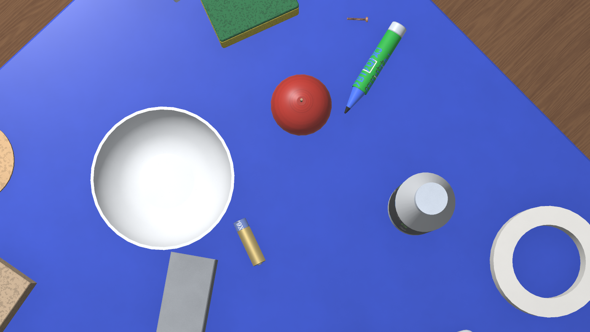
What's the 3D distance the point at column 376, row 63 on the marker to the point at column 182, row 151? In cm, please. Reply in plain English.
Looks like 22.4 centimetres.
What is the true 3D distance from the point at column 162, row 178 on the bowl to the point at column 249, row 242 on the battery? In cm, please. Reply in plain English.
About 11.5 centimetres apart.
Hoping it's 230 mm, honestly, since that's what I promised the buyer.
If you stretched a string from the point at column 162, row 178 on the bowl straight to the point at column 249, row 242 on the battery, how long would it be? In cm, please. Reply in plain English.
I'd say 11.5 centimetres.
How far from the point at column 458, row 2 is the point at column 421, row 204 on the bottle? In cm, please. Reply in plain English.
Just about 102 centimetres.
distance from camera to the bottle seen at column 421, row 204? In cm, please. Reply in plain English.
Estimated at 113.2 centimetres.
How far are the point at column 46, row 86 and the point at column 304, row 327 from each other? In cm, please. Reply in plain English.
They're about 37.5 centimetres apart.
